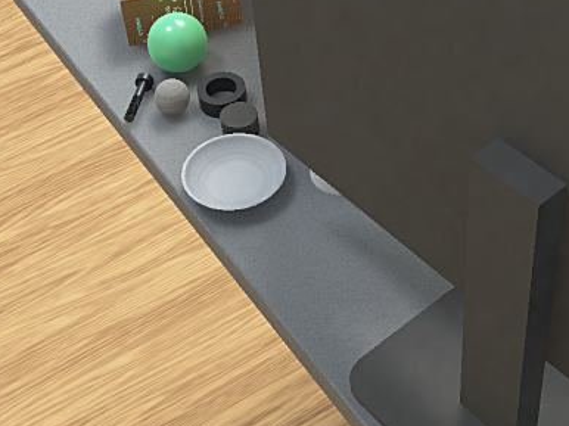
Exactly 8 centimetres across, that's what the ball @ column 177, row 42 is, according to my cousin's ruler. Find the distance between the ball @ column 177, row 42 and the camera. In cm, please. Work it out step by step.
Actual size = 8.0 cm (as stated)
Opposite edges: (156, 63), (198, 20)
Apparent size = sqrt((198 - 156)**2 + (63 - 20)**2) = 60 px
Focal length ~ 1170 px
Depth = focal length * actual size / apparent size = 1170 * 8.0 / 60 = 156.0 cm
